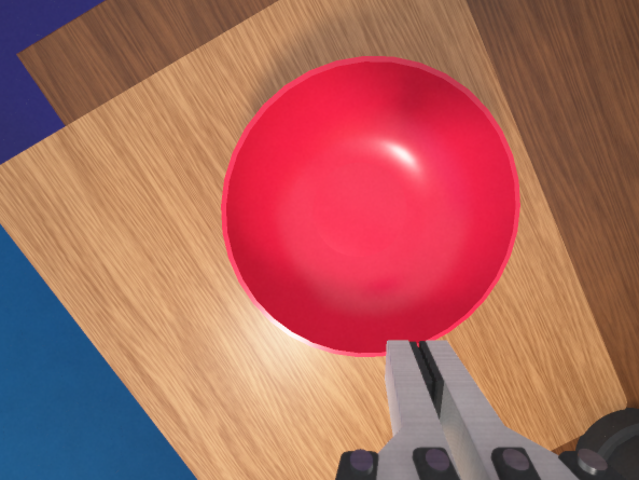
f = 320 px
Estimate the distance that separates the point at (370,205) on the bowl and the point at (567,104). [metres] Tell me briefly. 0.174 m or so.
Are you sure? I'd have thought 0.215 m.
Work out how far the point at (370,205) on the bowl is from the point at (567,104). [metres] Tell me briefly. It comes to 0.174 m.
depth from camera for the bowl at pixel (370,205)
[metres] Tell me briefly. Approximately 0.25 m.
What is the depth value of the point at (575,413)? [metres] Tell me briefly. About 0.295 m.
